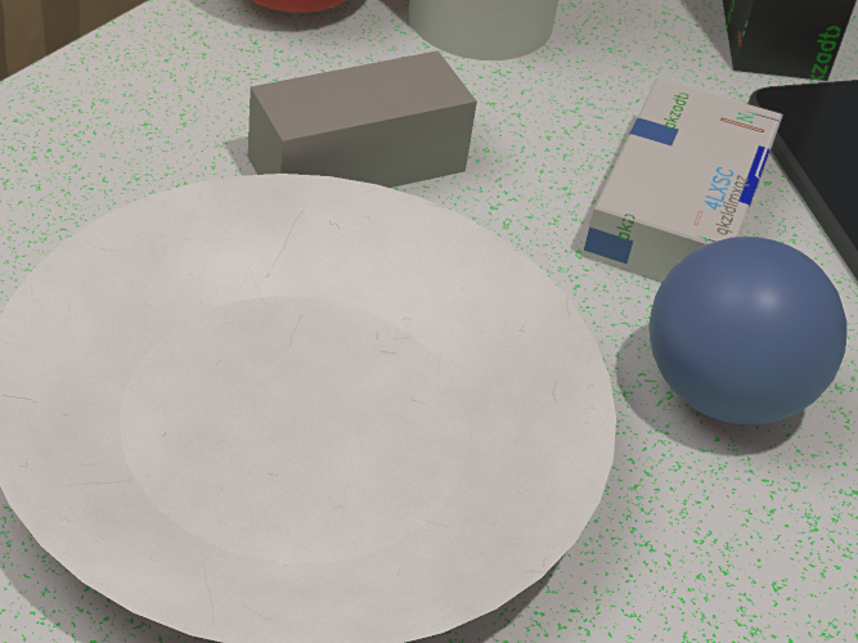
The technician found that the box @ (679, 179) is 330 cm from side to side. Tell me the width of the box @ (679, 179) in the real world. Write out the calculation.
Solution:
330 cm can't be right, so I'll go by the picture.
Distance ~ 51.3 cm
Edges: (616, 162), (749, 207)
Span in the image = sqrt((749 - 616)**2 + (207 - 162)**2) = 140 px
Focal length ~ 1500 px
True span = distance * span in the image / focal length = 51.3 * 140 / 1500 = 4.8 cm
